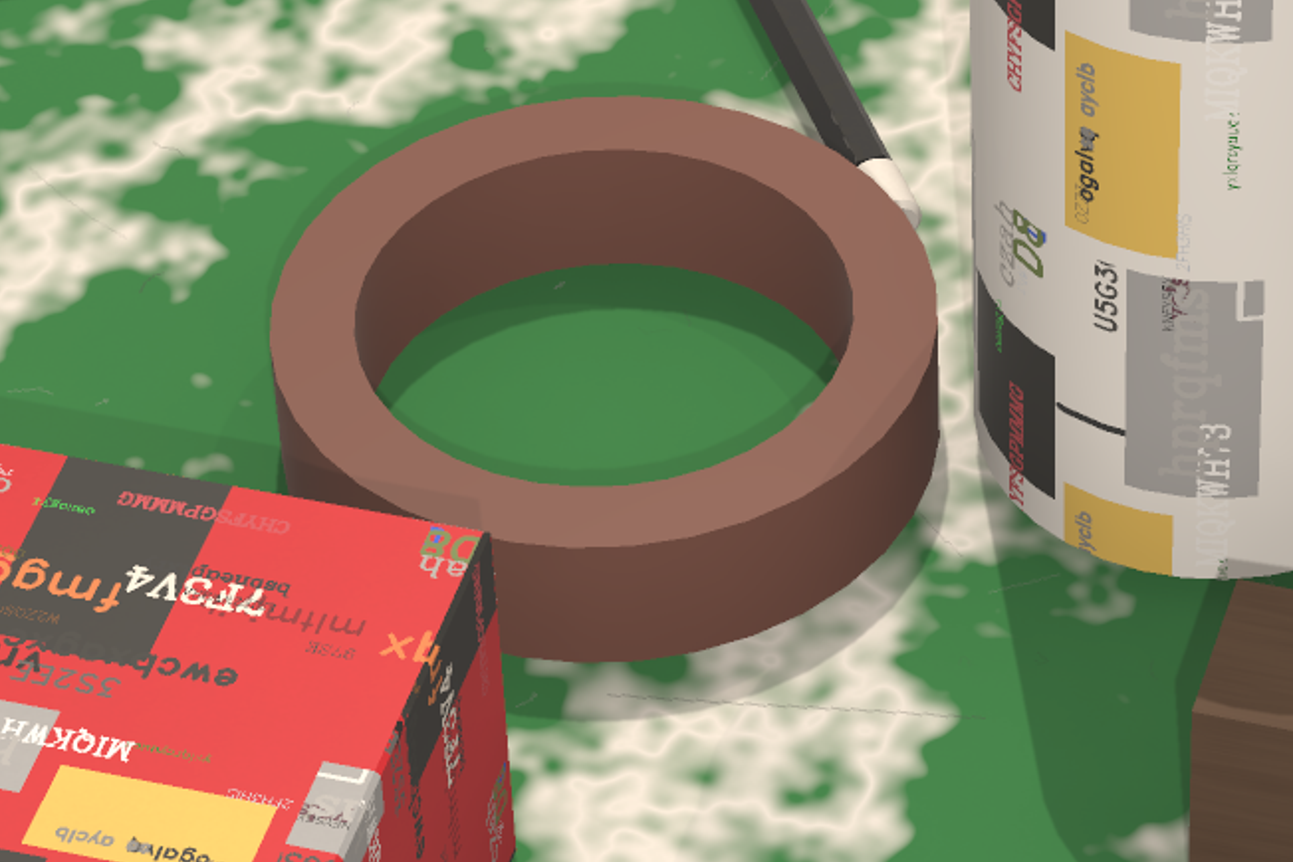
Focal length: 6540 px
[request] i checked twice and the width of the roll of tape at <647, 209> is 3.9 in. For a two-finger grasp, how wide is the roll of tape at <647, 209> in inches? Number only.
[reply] 3.9
